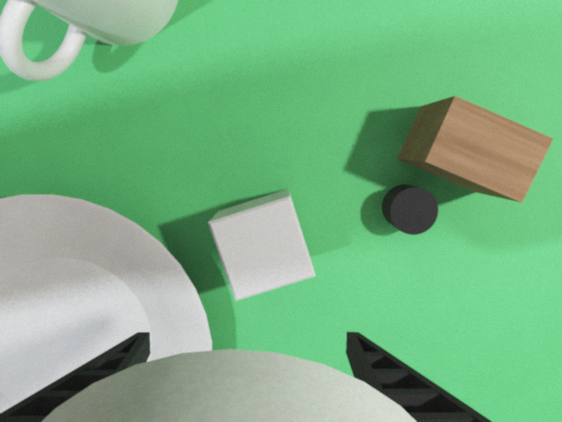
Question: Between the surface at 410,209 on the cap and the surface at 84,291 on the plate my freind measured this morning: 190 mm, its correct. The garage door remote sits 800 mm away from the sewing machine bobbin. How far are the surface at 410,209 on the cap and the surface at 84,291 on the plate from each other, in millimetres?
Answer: 190 mm

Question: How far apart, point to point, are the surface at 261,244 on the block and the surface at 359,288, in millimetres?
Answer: About 78 mm

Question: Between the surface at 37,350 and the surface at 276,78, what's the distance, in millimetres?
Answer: About 211 mm

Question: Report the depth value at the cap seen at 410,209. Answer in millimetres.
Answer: About 237 mm

